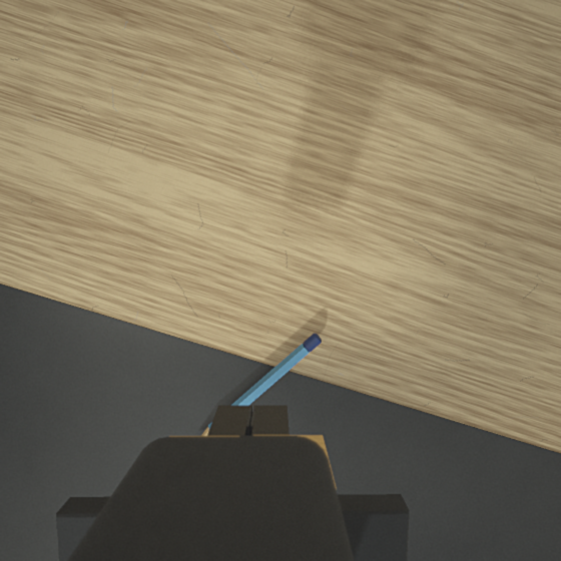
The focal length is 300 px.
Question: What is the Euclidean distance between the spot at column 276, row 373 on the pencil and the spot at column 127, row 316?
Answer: 9.4 cm.

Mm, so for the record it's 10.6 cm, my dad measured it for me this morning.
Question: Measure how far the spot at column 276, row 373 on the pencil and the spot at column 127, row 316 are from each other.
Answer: 10.6 cm.

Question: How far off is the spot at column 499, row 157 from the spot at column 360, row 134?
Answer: 8.6 cm.

